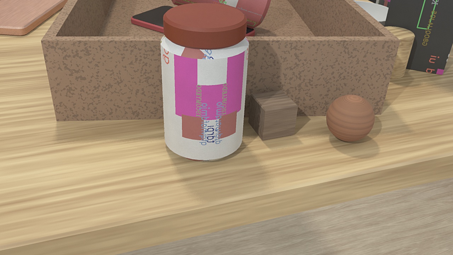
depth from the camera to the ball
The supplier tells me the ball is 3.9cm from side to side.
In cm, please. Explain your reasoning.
Real size = 3.9 cm, as given
Opposite edges: (333, 135), (367, 101)
Apparent size = √((367 - 333)² + (135 - 101)²) = 48 px
Focal length ≈ 440 px
Depth = focal length × real size / apparent size = 440 × 3.9 / 48 = 35.8 cm
